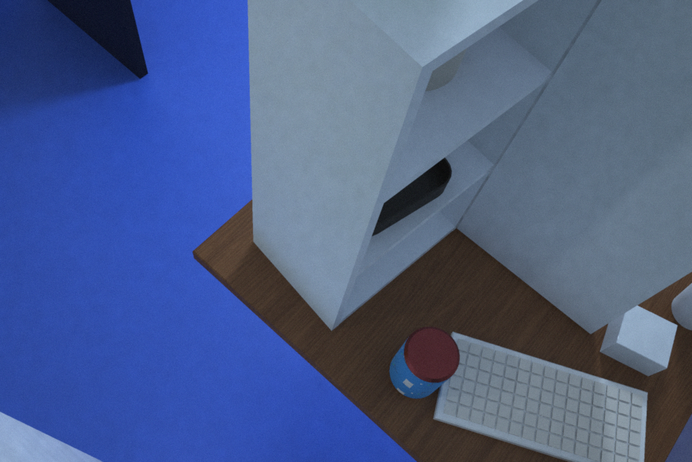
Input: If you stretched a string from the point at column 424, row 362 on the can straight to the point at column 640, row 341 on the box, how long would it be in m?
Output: approx. 0.351 m
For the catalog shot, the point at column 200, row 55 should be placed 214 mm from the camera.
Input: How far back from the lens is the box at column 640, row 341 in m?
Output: approx. 0.914 m
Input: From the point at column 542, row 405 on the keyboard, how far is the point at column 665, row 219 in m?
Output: approx. 0.327 m
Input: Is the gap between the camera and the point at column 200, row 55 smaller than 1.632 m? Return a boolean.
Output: false
